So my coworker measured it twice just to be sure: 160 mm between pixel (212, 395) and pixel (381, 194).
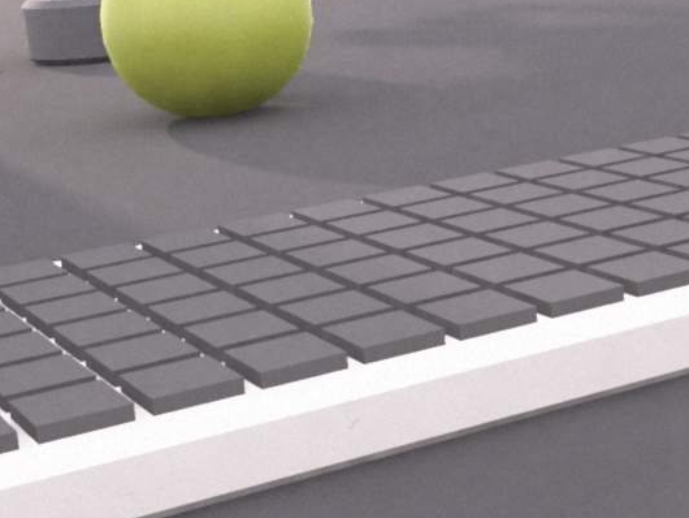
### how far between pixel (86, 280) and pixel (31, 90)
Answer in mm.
About 521 mm.

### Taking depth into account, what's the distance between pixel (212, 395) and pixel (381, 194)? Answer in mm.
160 mm.

